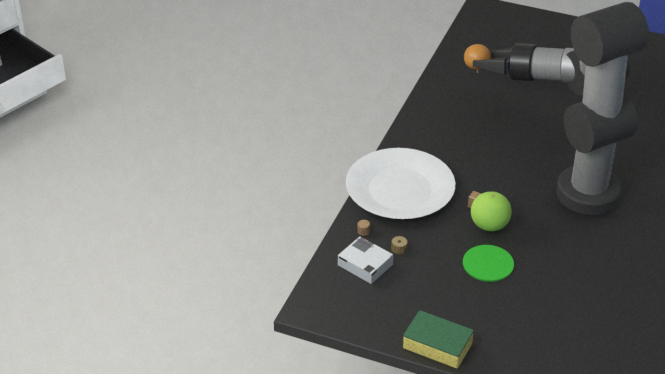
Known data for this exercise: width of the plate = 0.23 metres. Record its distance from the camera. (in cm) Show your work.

Real size ≈ 23.0 cm (your figure)
Edges: (346, 183), (454, 183)
Size in pixels = 454 − 346 = 108 px
Focal length ≈ 1260 px
Distance = focal length × real size ÷ size in pixels = 1260 × 23.0 ÷ 108 = 268.3 cm
